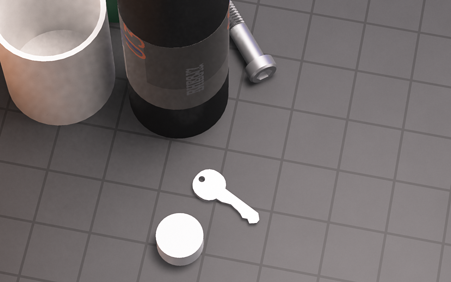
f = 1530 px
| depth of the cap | 34 inches. |
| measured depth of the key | 35 inches. |
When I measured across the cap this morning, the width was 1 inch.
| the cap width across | 1 inch. |
